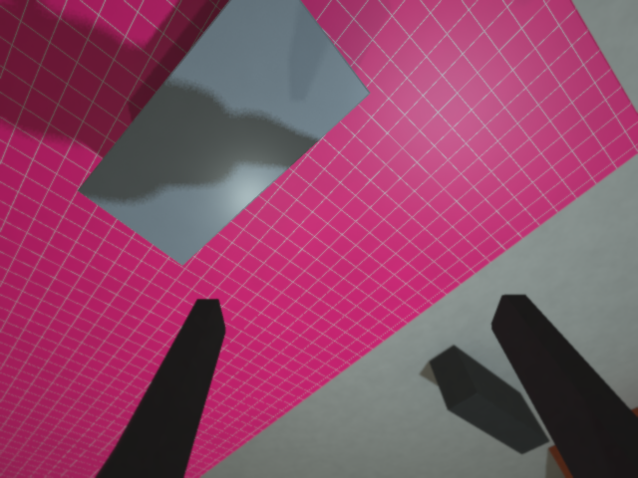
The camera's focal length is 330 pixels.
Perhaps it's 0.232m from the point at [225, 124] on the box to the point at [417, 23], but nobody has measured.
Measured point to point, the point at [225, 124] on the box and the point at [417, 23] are 0.15m apart.
